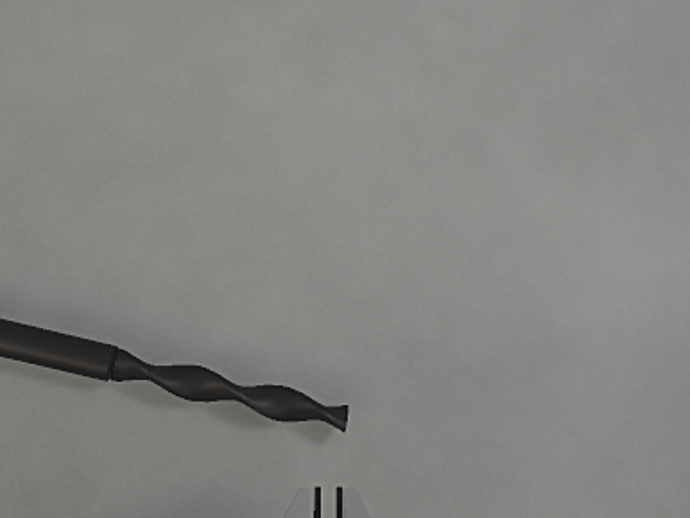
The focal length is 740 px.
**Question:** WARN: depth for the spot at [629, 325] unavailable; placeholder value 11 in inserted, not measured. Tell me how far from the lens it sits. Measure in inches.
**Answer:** Approximately 8 in.

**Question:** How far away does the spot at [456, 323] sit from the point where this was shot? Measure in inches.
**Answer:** Approximately 8 in.

